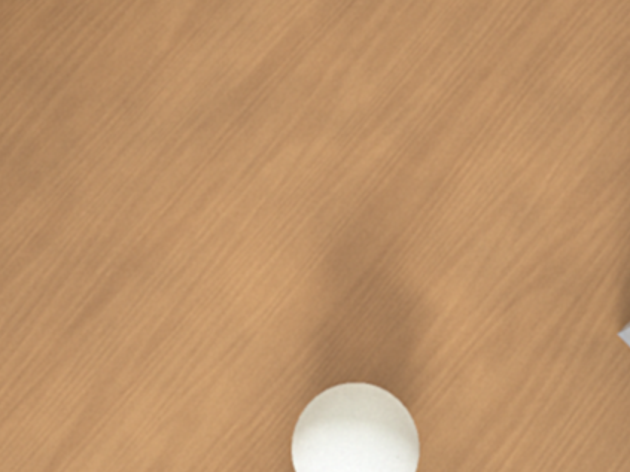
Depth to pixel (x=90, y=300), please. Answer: Pixel (x=90, y=300) sits about 30.4 centimetres away.
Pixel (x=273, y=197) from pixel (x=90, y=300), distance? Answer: About 7.9 centimetres apart.
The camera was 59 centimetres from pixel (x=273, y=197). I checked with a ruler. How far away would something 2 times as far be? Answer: That comes to 118 centimetres.
